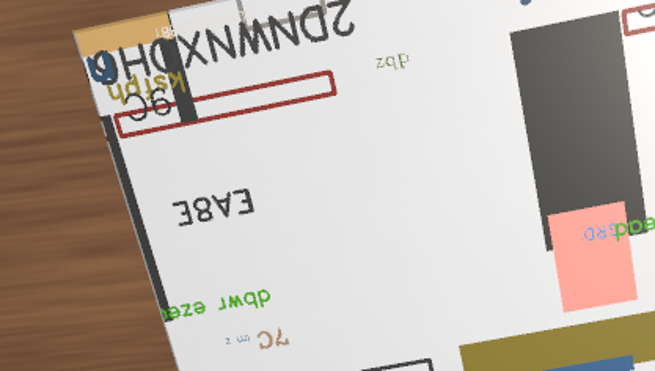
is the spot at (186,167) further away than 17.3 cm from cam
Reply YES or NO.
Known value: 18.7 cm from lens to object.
YES
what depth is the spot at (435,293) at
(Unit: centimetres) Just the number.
18.6
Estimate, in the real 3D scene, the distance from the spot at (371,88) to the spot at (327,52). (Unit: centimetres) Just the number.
1.1
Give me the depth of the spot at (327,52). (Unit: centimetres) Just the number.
17.8
